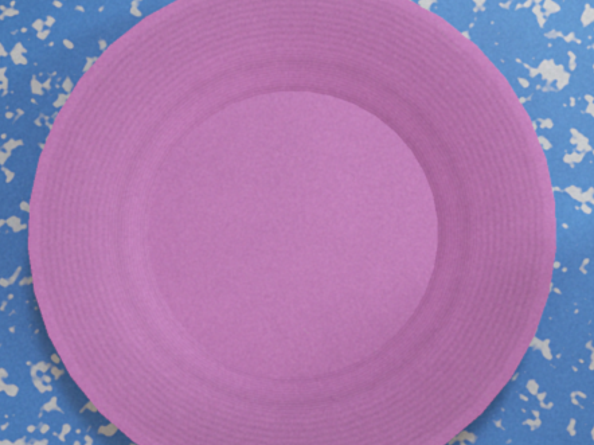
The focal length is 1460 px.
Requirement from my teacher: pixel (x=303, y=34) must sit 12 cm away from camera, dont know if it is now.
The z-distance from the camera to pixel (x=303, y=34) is 45.9 cm.
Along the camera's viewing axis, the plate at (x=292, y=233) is 45.4 cm out.
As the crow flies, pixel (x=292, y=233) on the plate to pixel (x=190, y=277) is 3.4 cm.
